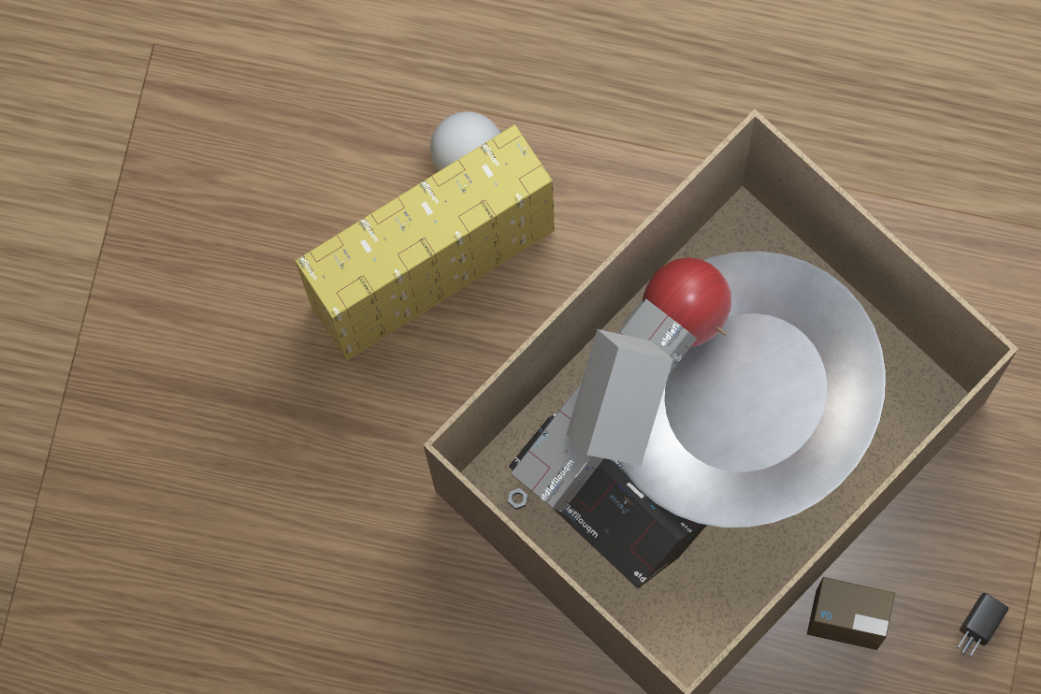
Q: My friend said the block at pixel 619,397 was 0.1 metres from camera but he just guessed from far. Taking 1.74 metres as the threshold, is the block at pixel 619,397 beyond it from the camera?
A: yes
